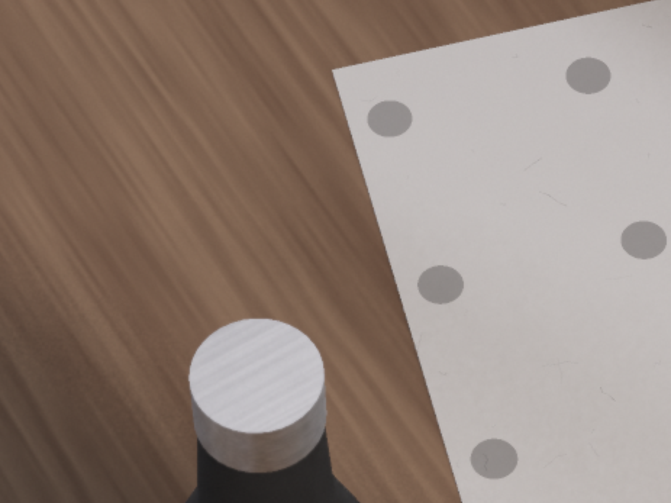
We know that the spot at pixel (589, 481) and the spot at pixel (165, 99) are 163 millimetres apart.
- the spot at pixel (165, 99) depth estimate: 1310 millimetres
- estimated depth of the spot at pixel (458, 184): 1291 millimetres
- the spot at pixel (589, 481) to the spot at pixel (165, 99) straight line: 163 millimetres
